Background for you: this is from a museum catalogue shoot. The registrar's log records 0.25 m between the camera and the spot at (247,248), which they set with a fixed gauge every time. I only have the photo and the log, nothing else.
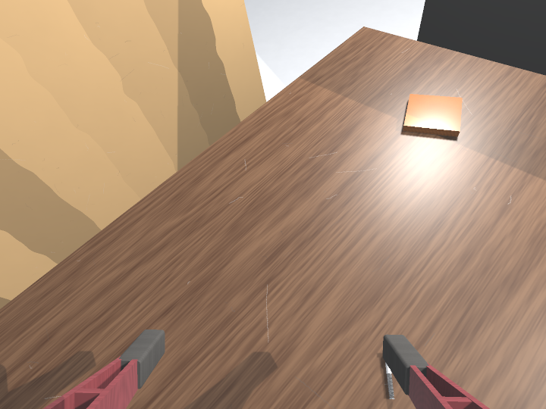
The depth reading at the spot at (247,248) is 0.25 m.
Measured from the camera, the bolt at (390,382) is 0.181 m away.
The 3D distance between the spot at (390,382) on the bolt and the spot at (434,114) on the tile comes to 0.23 m.
